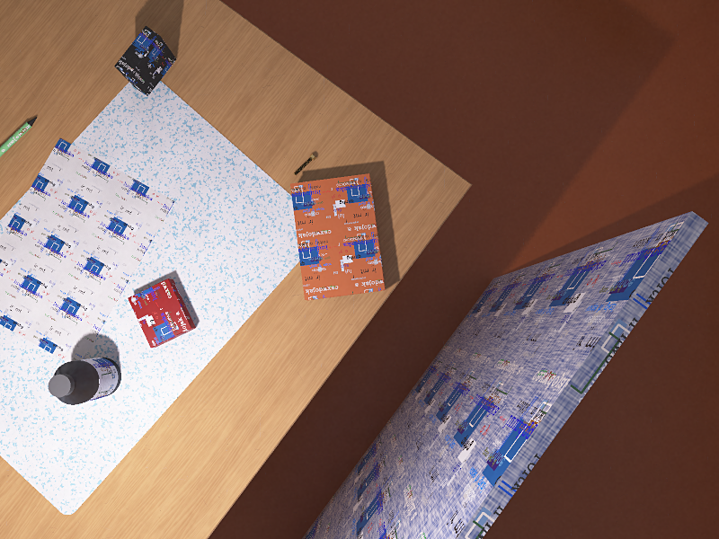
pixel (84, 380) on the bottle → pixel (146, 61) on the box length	46.9 centimetres
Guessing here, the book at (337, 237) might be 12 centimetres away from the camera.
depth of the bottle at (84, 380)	93 centimetres
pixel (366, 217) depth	103.3 centimetres
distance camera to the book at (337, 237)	103.1 centimetres
